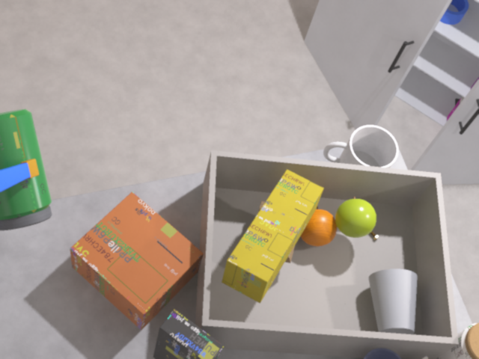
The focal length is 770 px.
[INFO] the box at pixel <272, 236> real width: 3 in.
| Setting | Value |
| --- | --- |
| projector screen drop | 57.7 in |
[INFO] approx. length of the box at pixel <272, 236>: 8.6 in.
